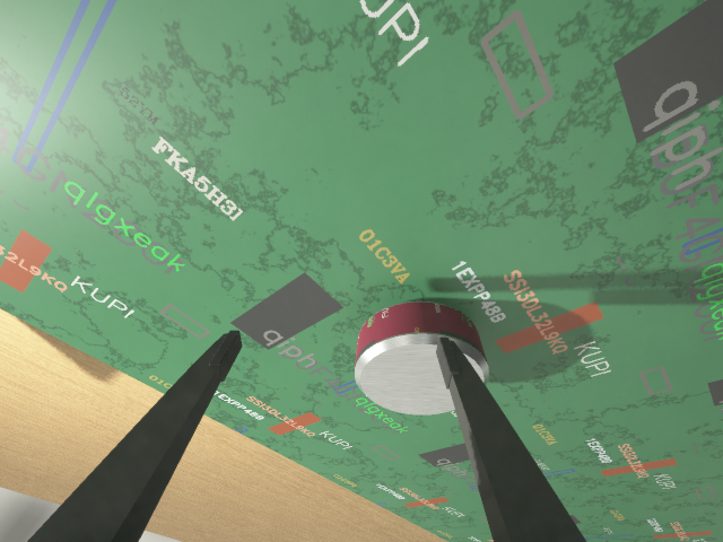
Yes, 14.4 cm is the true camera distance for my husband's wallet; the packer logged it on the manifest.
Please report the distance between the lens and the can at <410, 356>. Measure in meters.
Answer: Approx. 0.177 m.
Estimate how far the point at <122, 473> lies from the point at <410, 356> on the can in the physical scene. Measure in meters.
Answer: Approx. 0.132 m.
